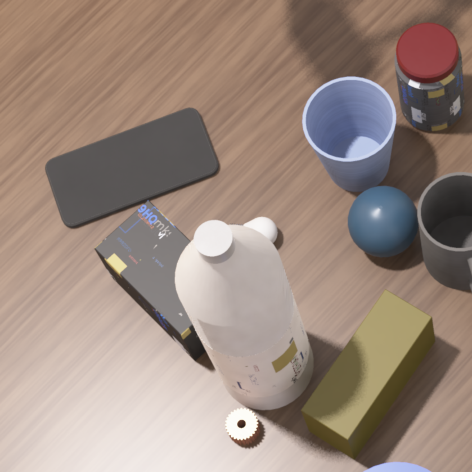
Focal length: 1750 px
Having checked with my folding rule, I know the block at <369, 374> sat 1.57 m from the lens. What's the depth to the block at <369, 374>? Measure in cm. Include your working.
Distance from the camera ≈ 157.0 cm (as stated)
Answer: 157.0 cm
